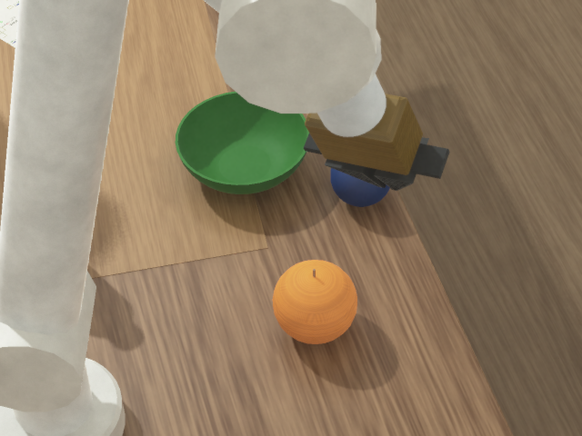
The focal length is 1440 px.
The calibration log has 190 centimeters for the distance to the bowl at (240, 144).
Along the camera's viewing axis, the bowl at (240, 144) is 190 centimeters out.
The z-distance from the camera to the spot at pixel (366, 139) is 118.2 centimeters.
